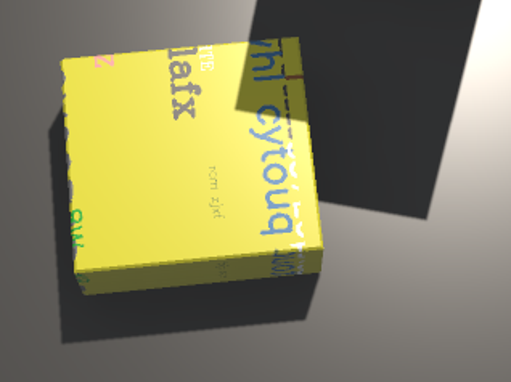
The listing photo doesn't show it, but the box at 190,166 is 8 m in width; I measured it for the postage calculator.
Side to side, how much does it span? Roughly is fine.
It looks closer to 8 cm, so I'd double-check that 8 m.
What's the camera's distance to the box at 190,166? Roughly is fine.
Approx. 48 cm.
